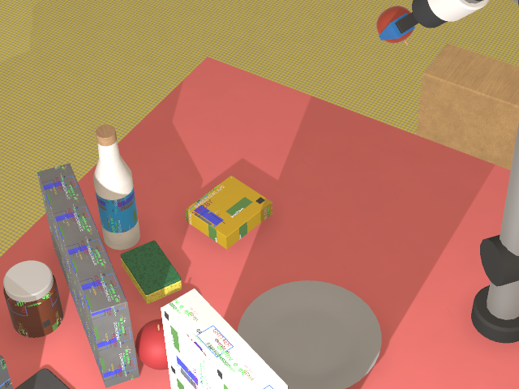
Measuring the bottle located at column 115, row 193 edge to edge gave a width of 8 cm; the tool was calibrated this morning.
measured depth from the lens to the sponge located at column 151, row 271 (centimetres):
233
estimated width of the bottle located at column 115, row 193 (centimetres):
8
